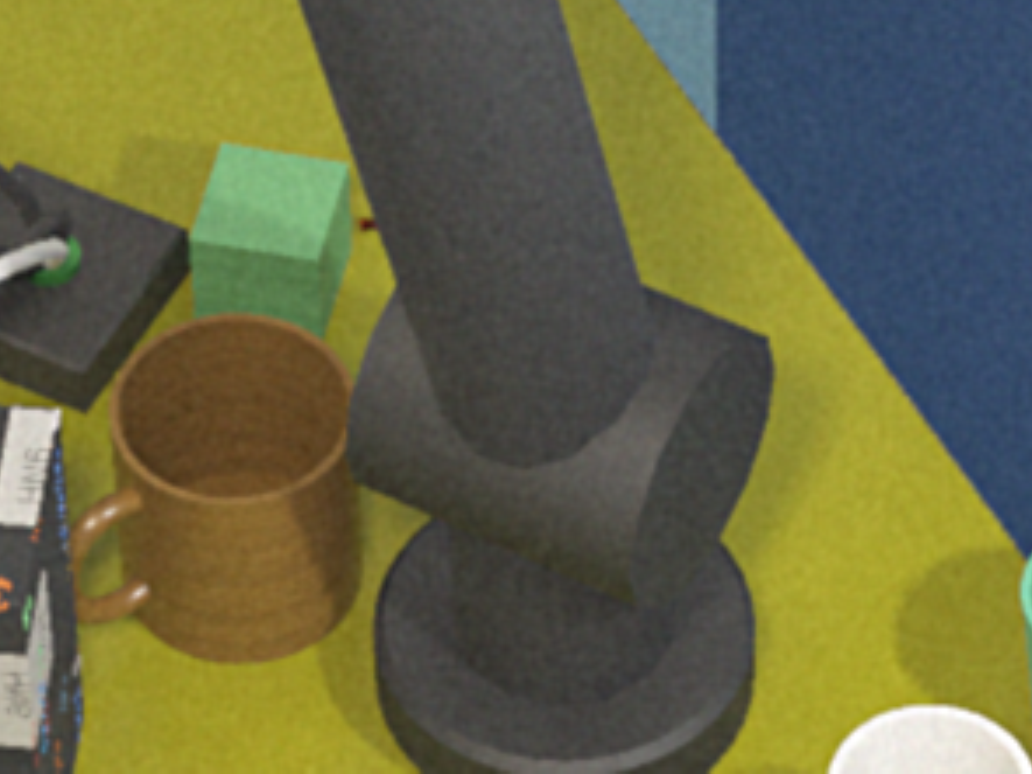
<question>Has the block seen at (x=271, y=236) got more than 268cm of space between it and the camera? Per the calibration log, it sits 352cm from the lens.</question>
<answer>yes</answer>
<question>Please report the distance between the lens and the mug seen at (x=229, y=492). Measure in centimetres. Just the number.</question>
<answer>349</answer>
